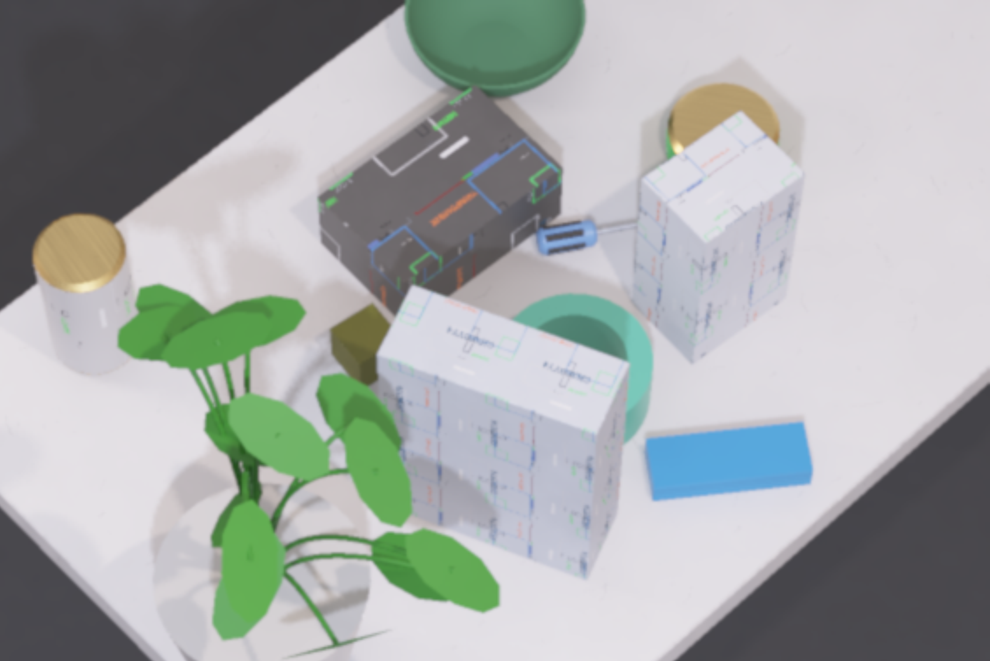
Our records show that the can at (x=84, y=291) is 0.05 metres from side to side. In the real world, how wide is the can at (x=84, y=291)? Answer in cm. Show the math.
True size ≈ 5.0 cm, as given
No estimate is needed, so the answer is 5.0 cm.
